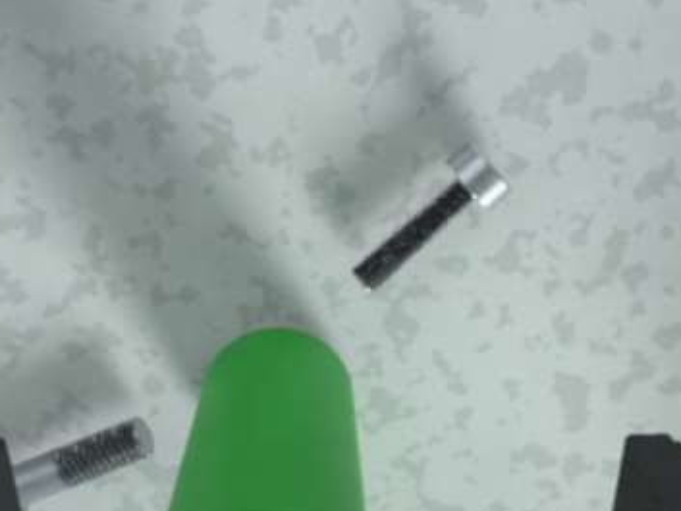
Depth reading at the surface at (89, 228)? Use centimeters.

16

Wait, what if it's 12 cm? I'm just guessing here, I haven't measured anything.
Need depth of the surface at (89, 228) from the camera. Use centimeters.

16

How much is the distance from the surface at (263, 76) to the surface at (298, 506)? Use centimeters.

7.7

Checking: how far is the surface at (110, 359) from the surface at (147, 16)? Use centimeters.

6.1

